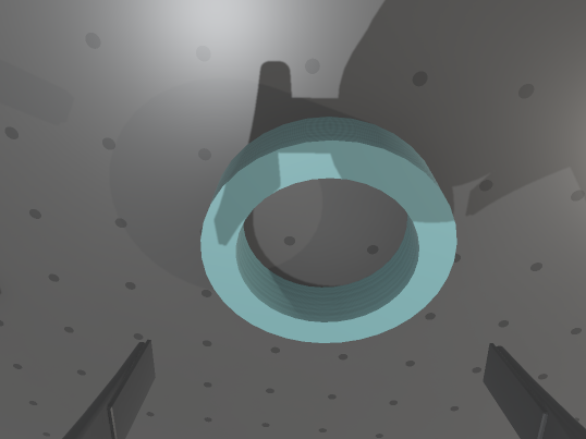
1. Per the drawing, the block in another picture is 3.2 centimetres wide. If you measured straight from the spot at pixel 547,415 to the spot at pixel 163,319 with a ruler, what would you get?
19 centimetres
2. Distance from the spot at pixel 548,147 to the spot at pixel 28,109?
21 centimetres
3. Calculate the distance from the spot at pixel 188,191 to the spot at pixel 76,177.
5 centimetres
